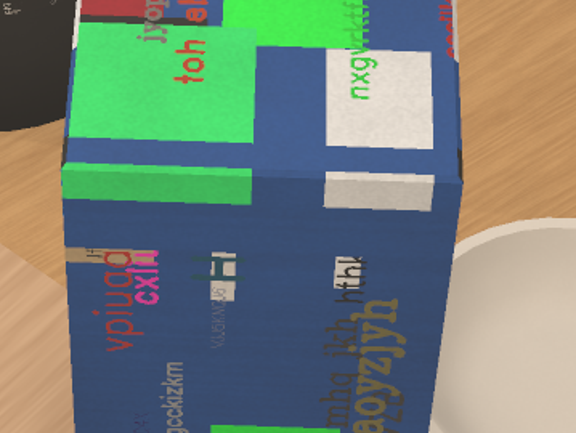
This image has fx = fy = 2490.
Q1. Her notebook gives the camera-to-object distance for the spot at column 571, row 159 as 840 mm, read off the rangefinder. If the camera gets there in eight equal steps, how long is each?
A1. 105 mm

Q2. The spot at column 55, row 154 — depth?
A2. Approx. 833 mm

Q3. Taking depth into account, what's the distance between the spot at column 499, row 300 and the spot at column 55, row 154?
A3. Approx. 159 mm

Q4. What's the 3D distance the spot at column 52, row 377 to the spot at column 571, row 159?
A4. Approx. 195 mm

